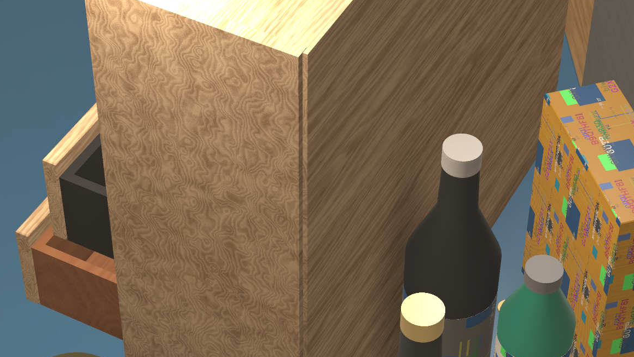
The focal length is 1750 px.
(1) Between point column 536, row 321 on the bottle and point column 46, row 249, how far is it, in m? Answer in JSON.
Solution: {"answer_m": 0.39}
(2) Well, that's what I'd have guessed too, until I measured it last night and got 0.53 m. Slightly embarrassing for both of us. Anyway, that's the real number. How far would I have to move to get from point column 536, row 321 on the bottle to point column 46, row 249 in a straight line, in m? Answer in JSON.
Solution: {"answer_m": 0.53}
